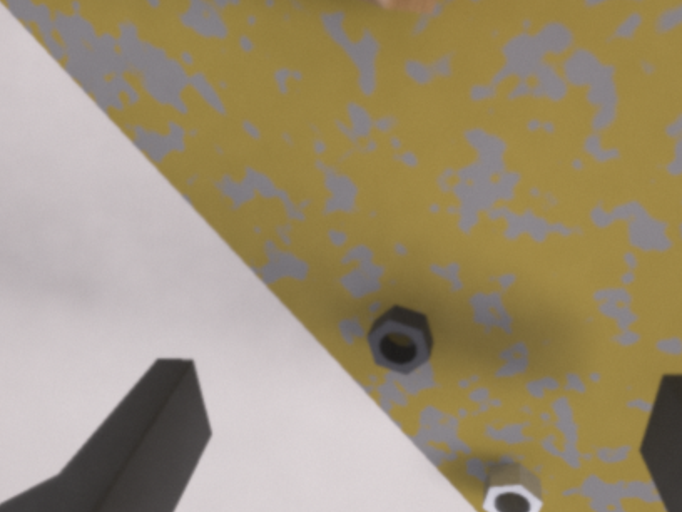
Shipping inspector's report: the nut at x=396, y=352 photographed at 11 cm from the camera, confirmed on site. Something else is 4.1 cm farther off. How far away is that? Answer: 15.1 cm.
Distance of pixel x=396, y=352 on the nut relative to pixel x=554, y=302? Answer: Approximately 3.7 cm.
